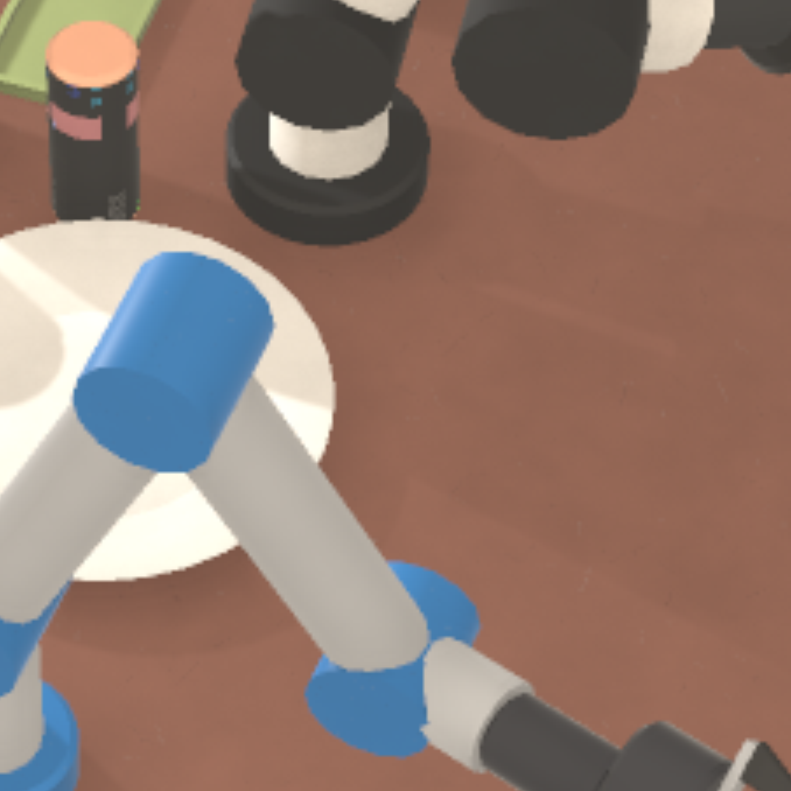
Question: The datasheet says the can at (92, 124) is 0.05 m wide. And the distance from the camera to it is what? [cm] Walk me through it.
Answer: Actual size ≈ 5.0 cm (from the question)
Edges: (50, 122), (138, 122)
Apparent size = 138 − 50 = 88 px
Focal length ≈ 3780 px
Distance = focal length × actual size / apparent size = 3780 × 5.0 / 88 = 214.8 cm
